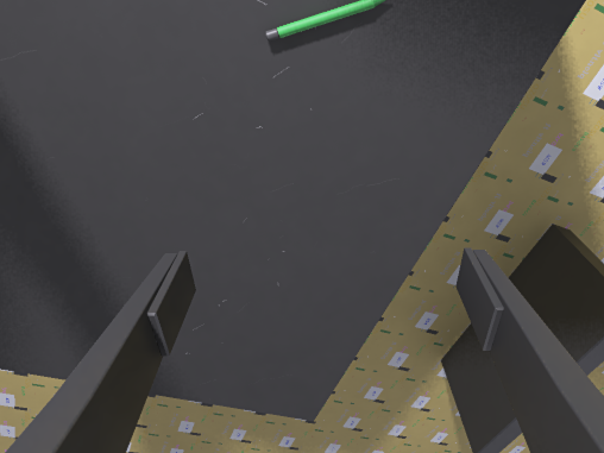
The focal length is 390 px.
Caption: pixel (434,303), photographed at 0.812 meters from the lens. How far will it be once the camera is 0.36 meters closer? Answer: That comes to 0.452 meters.
